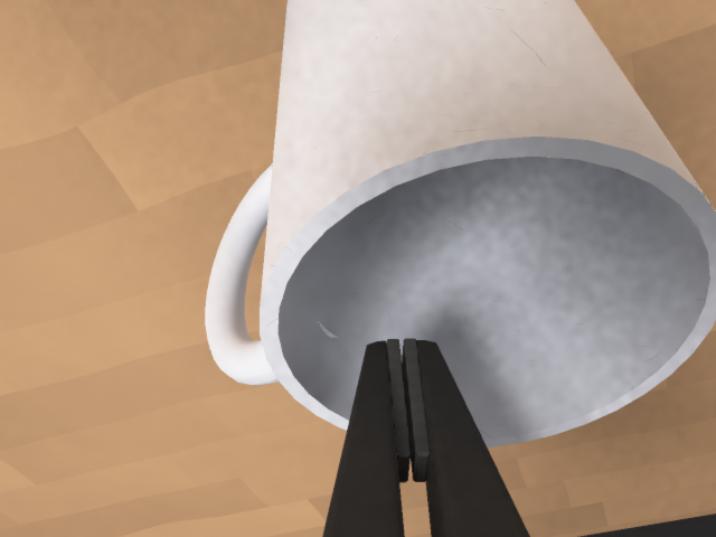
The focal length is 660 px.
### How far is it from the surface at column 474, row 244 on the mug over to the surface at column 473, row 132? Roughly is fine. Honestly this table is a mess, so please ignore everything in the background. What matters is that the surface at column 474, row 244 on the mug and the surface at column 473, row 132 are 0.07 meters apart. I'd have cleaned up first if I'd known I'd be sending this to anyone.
I get 0.07 meters.

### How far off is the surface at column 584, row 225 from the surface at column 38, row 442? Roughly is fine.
Straight line: 0.23 meters.

